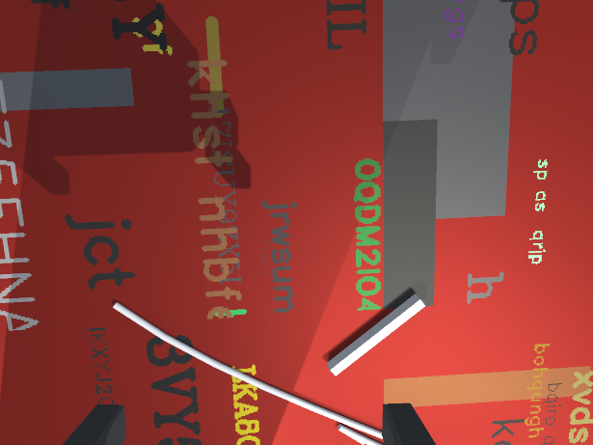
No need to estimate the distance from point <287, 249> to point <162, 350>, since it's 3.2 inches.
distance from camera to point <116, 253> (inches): 8.8
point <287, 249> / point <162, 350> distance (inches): 3.2
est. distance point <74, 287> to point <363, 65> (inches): 6.8
